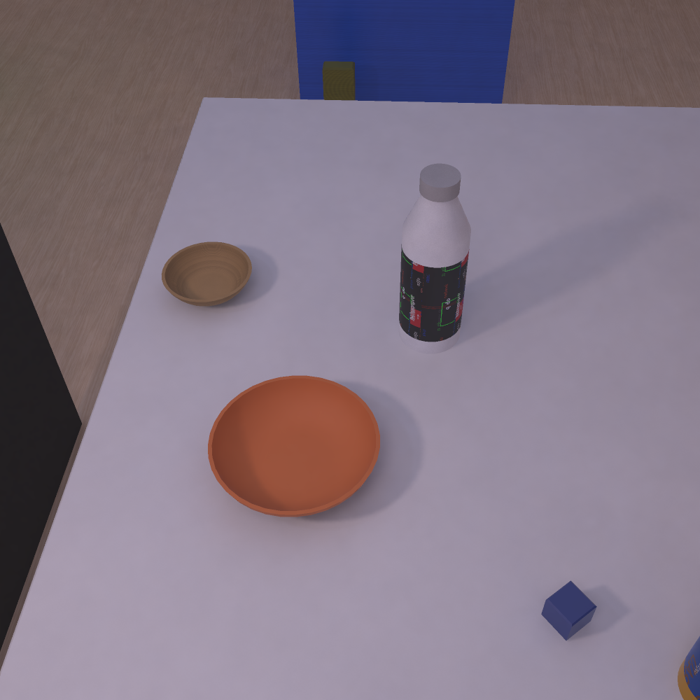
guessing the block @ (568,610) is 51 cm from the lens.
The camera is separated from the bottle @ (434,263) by 64.7 cm.
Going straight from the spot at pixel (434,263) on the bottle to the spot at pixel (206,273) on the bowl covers 24.6 cm.
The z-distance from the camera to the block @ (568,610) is 53.9 cm.
